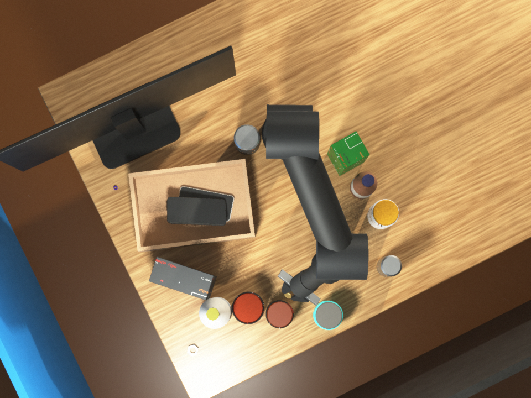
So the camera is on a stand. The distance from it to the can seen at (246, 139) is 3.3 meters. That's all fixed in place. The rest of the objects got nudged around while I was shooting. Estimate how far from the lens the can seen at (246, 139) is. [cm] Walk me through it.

Distance ~ 330.0 cm (your figure)
No estimate is needed, so the answer is 330.0 cm.
